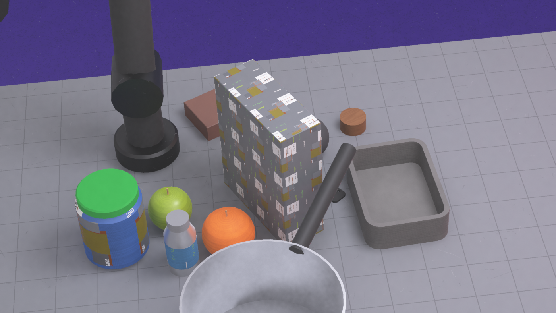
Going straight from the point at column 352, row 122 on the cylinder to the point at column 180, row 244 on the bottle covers 0.36 m.
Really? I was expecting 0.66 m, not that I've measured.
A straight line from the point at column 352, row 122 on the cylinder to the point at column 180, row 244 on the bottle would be 0.36 m long.
